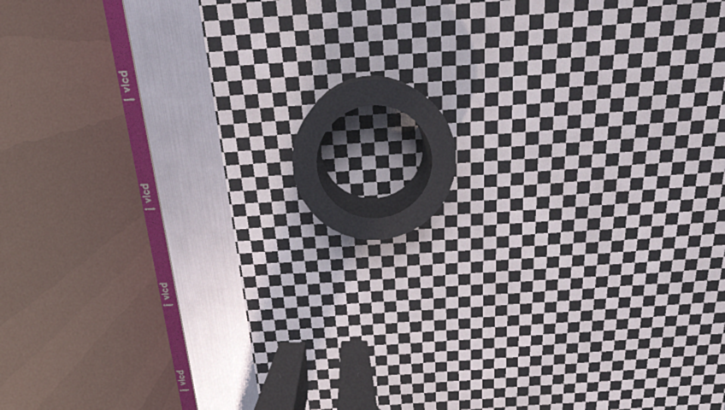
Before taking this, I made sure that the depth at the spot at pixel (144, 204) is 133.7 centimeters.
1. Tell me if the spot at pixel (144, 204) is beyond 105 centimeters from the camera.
yes
